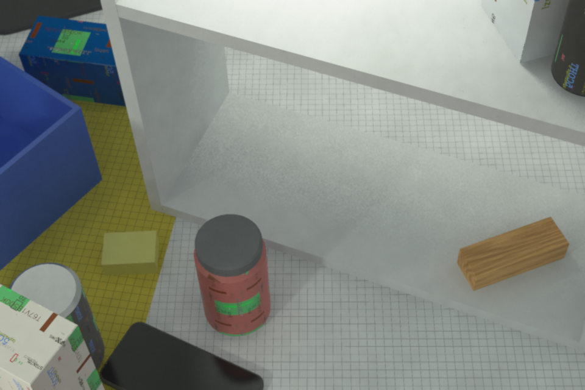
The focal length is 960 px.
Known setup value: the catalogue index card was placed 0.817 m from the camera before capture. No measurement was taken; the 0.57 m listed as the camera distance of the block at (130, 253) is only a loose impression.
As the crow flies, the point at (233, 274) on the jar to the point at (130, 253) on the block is 0.172 m.
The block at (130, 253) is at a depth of 0.988 m.
